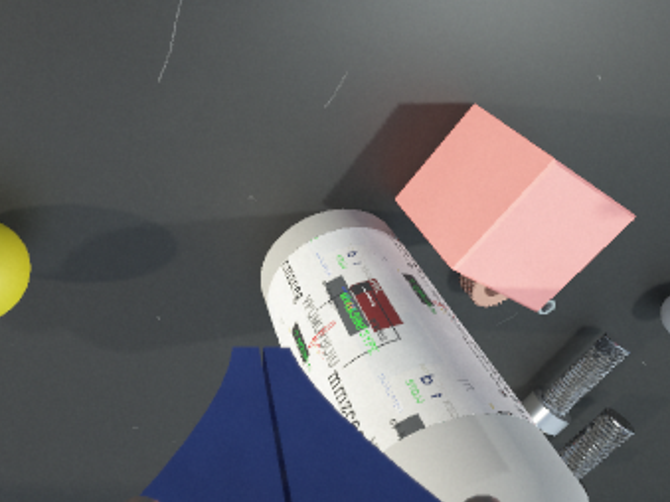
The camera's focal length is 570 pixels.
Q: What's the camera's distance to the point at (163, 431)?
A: 0.316 m
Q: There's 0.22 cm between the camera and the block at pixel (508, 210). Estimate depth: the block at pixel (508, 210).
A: It looks closer to 0.222 m, so I'd double-check that 0.22 cm.
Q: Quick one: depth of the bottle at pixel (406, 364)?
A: 0.195 m
